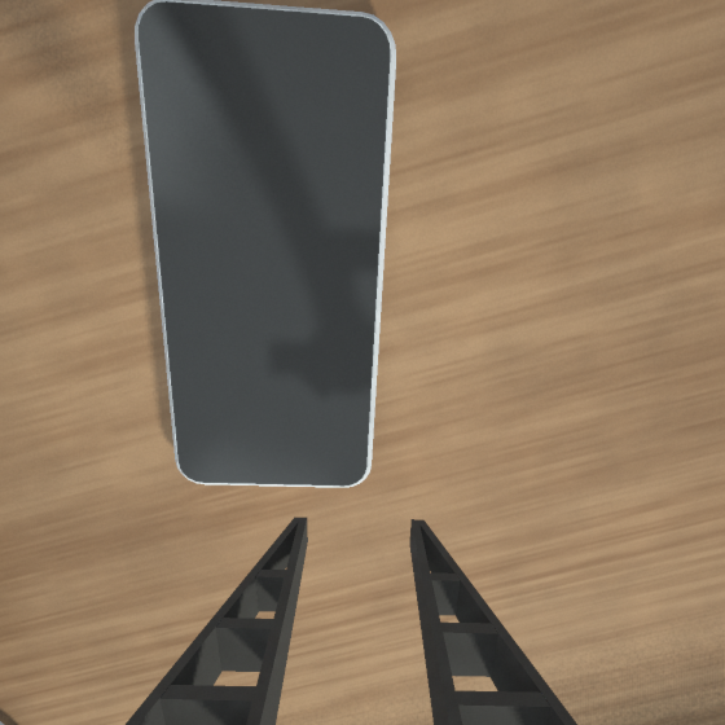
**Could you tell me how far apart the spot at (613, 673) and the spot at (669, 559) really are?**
roughly 7.3cm

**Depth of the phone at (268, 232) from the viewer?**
roughly 12.4cm

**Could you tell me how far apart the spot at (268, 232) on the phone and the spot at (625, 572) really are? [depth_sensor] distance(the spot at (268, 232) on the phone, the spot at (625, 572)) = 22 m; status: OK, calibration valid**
That 22 m doesn't fit this picture. I'd estimate 21.7cm.

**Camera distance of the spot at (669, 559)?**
roughly 17.6cm

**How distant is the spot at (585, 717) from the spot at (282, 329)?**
roughly 26.2cm

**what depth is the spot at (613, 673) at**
roughly 19.5cm

